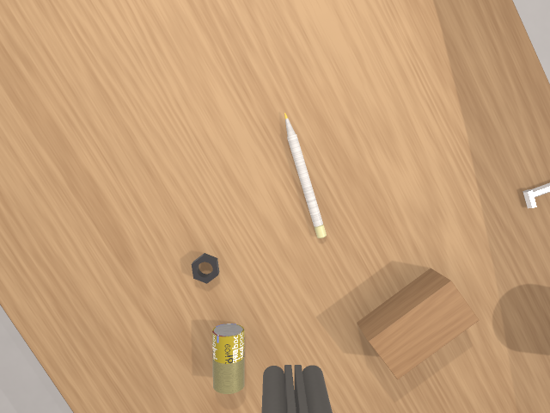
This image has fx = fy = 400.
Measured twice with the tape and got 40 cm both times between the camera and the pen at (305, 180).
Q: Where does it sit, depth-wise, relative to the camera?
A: 40 cm
